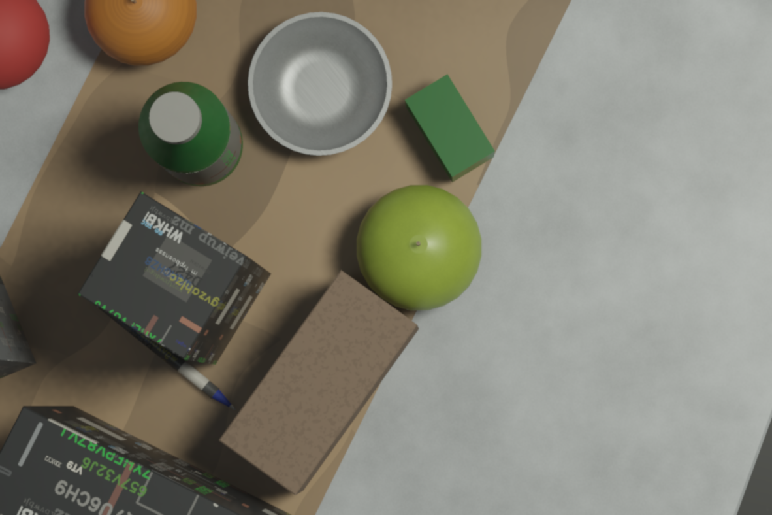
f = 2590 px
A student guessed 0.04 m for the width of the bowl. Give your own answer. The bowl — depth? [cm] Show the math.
Real size: about 9.3 cm
Opposite edges: (269, 134), (370, 33)
Size in the image = sqrt((370 - 269)^2 + (134 - 33)^2) = 143 px
Distance = focal length * real size / size in the image = 2590 * 9.3 / 143 = 168.4 cm
